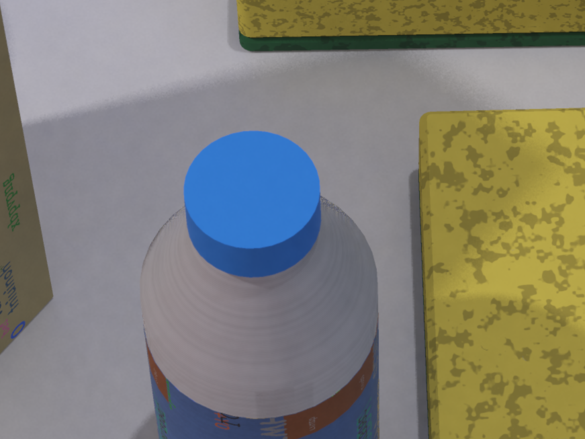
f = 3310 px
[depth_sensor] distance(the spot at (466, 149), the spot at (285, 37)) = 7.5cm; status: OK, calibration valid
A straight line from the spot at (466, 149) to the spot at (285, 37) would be 7.5cm long.
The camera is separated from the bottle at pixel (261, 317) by 74.3cm.
